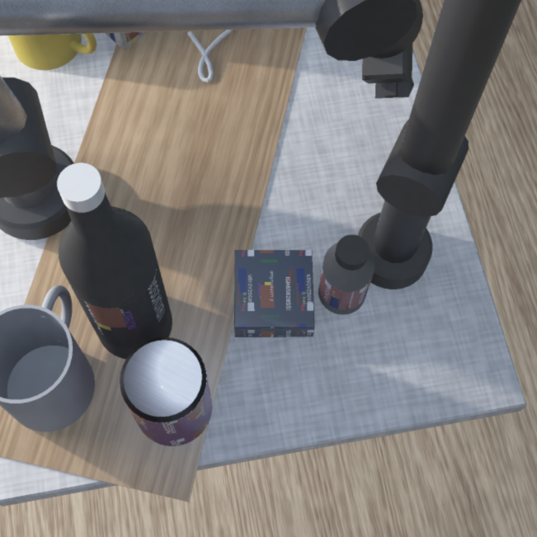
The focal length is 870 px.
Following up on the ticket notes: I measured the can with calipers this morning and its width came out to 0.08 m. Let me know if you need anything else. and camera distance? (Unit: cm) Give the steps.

True size = 8.0 cm (your figure)
Opposite edges: (130, 410), (206, 372)
Apparent size = sqrt((206 - 130)**2 + (410 - 372)**2) = 85 px
Depth = focal length * true size / apparent size = 870 * 8.0 / 85 = 81.9 cm
